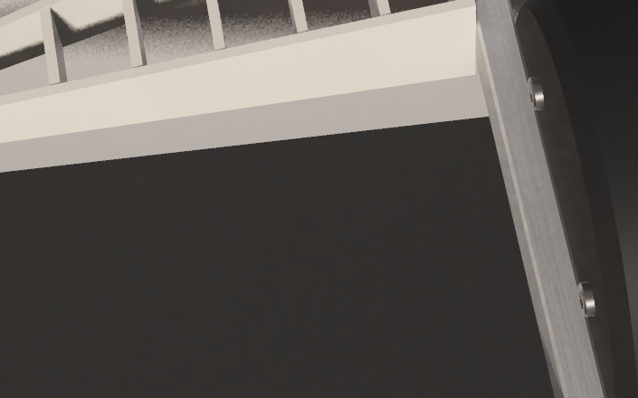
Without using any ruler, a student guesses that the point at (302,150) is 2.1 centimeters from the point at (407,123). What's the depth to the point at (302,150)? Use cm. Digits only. 55.6
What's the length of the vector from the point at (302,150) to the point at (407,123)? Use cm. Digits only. 2.7
